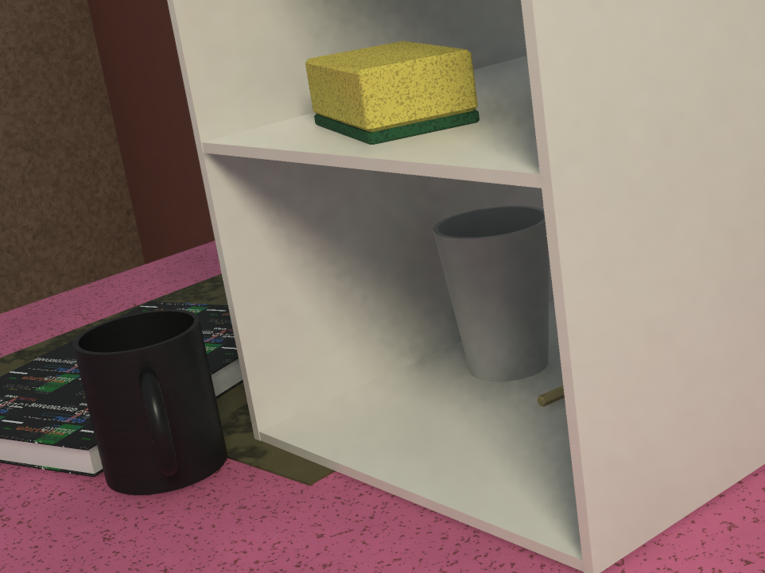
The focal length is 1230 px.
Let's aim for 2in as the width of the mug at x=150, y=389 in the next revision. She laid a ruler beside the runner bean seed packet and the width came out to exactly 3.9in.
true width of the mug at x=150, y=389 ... 3in.
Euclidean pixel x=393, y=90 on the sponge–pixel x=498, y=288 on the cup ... 7in.
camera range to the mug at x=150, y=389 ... 25in.
